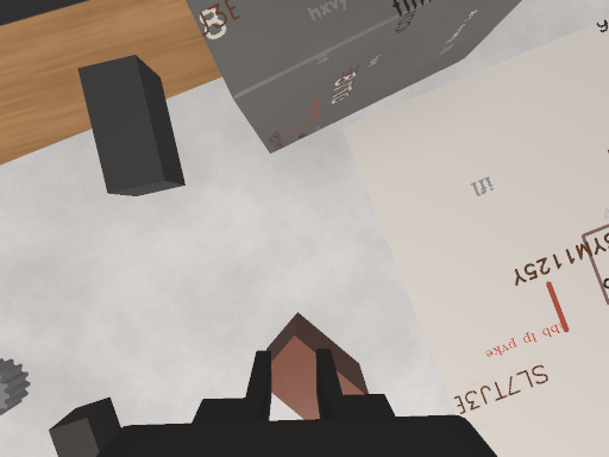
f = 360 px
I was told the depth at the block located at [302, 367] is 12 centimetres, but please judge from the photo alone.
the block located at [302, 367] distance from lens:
17 centimetres
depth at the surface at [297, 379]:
17 centimetres
